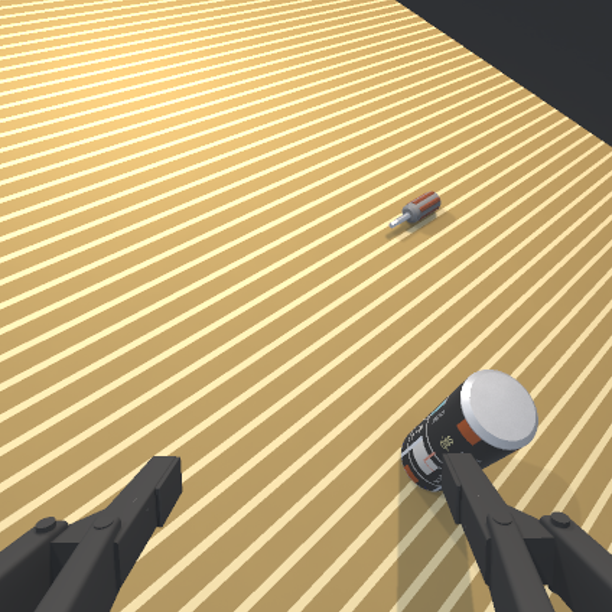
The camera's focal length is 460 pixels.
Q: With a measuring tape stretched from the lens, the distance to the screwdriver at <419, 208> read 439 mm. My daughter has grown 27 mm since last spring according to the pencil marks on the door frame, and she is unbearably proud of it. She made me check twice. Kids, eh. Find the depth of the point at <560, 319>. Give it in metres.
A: roughly 0.415 m
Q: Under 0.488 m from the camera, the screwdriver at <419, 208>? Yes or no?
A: yes
